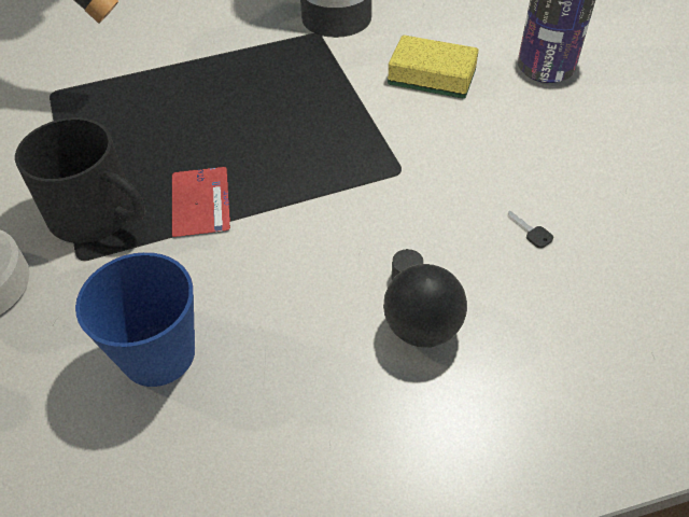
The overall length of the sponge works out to 9.3 centimetres.
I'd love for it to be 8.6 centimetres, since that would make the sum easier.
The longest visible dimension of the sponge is 9.3 centimetres.
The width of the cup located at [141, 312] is 8.1 centimetres.
